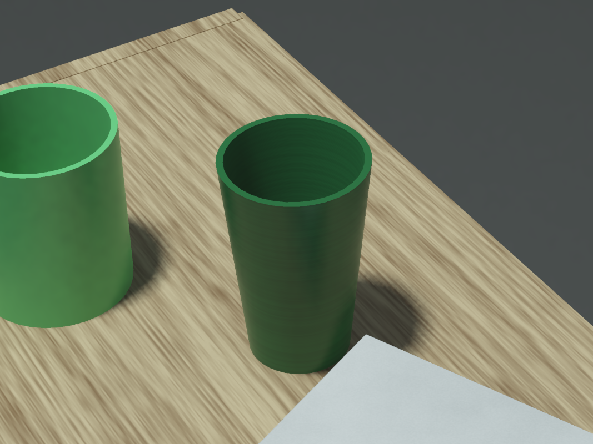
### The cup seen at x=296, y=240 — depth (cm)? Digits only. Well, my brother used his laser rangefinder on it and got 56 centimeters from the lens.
56

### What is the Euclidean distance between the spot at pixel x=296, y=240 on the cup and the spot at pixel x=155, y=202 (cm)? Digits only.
13.2

